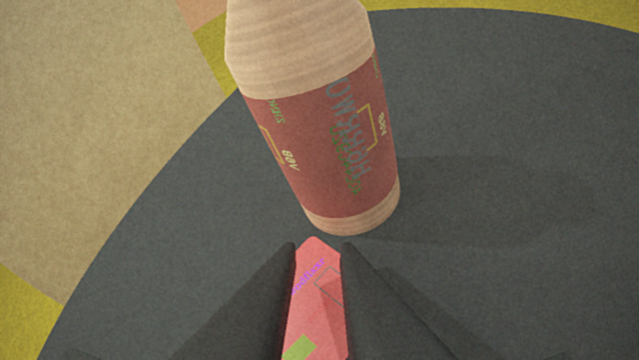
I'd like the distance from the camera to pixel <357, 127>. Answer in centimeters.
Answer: 9.9 centimetres
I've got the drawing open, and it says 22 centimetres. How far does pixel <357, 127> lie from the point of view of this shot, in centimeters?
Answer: 22 centimetres
